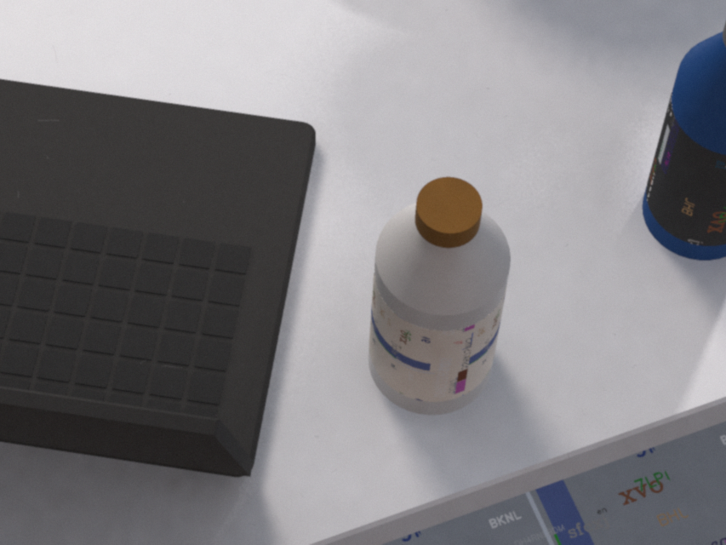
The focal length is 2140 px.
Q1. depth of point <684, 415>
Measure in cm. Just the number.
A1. 108

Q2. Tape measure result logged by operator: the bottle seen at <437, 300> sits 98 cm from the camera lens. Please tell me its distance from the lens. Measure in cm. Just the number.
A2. 98

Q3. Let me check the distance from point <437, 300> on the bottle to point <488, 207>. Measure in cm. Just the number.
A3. 17

